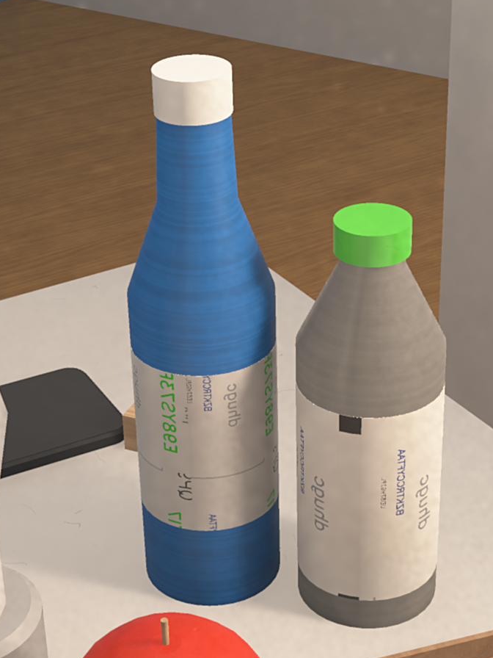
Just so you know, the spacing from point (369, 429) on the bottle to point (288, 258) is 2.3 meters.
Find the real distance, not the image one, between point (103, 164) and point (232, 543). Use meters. I get 2.712 meters.
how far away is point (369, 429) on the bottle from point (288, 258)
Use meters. 2.3 meters
